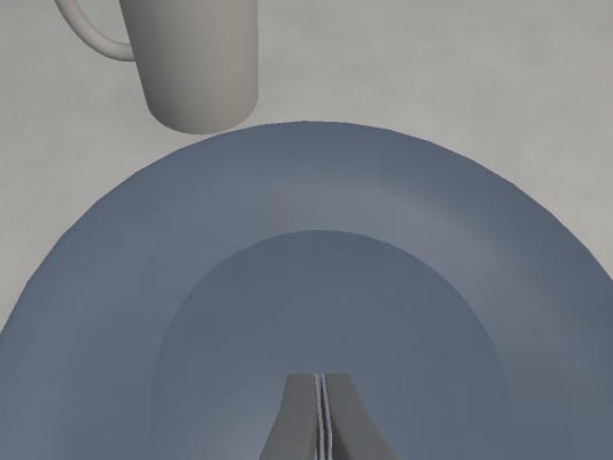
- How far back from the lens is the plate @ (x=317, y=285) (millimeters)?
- 221 millimeters
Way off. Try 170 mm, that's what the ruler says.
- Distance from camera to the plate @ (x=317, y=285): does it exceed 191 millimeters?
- no
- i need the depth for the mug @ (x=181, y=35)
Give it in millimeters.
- 166 millimeters
